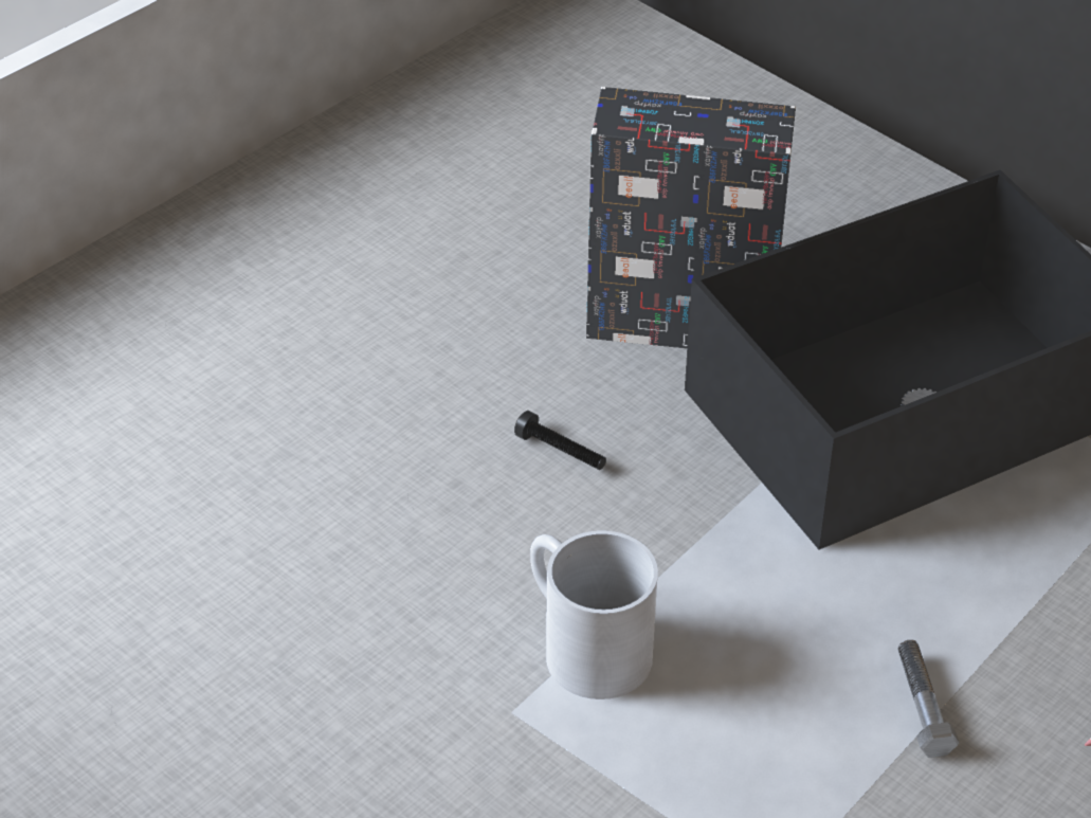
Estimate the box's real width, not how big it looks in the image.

Approx. 0.15 m

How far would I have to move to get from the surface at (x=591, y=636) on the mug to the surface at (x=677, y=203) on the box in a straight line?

Approx. 0.39 m

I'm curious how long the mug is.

Approx. 0.12 m

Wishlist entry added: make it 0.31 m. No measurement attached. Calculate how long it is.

Approx. 0.12 m

